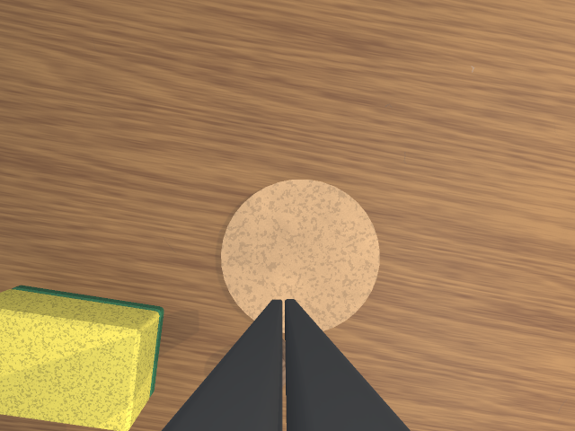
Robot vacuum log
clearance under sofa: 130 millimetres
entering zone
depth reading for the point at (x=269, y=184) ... 177 millimetres
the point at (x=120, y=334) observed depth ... 152 millimetres
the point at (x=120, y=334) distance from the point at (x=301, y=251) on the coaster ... 112 millimetres
